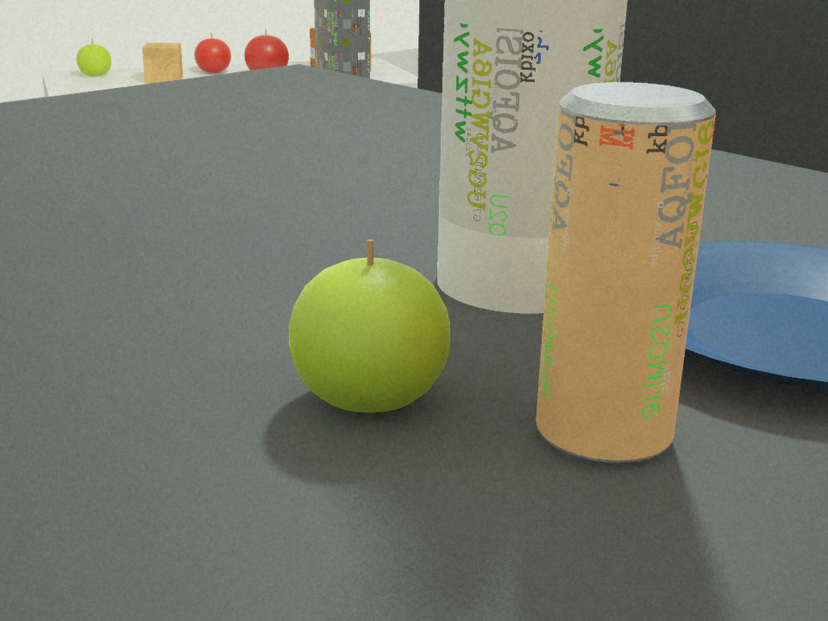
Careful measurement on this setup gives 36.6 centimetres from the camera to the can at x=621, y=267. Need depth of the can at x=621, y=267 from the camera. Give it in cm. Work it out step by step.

Depth ≈ 36.6 cm, as given
There's nothing to calculate: the depth is 36.6 cm.
